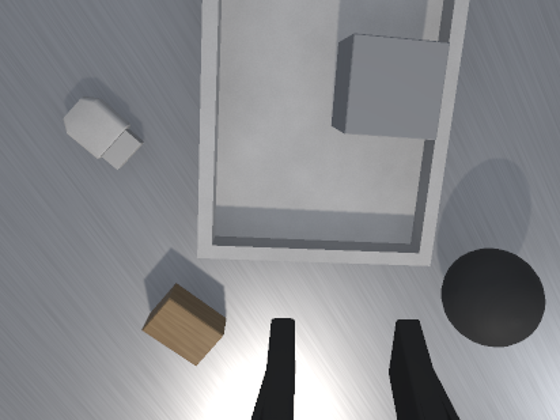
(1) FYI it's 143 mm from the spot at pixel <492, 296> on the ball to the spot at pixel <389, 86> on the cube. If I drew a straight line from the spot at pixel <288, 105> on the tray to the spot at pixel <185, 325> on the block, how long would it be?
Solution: 159 mm
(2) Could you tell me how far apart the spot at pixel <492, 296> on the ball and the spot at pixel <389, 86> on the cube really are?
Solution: 143 mm
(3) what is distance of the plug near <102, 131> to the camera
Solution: 281 mm
